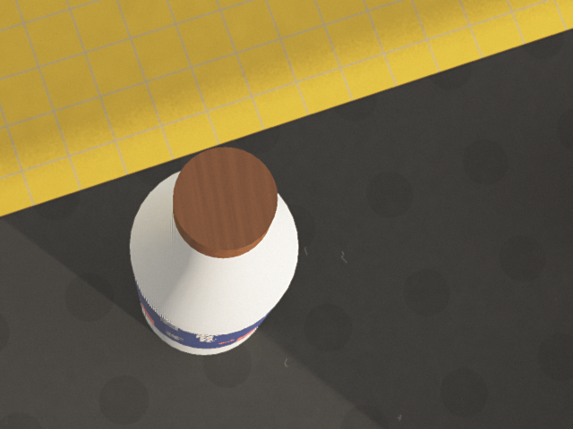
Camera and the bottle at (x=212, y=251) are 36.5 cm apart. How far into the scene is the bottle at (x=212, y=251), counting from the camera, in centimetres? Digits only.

36.5

